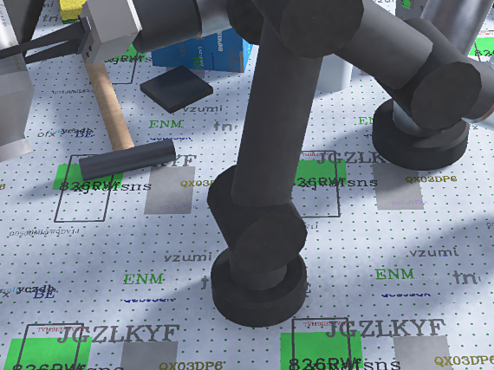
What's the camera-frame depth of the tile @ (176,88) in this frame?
1.27 metres
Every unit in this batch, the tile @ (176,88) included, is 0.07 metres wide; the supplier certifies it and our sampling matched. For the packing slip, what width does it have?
0.07 metres
